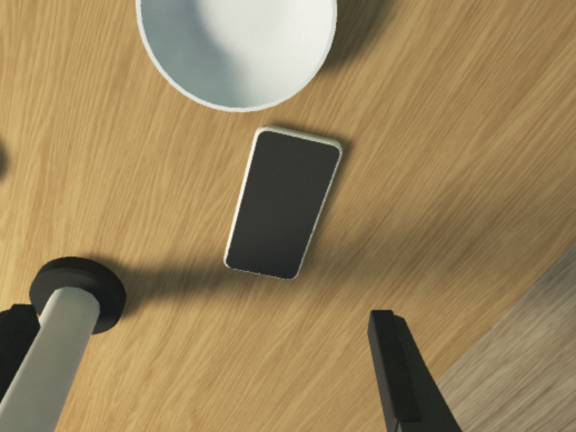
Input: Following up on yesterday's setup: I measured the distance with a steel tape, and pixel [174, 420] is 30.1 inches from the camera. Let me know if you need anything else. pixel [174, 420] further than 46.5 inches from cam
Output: Nope
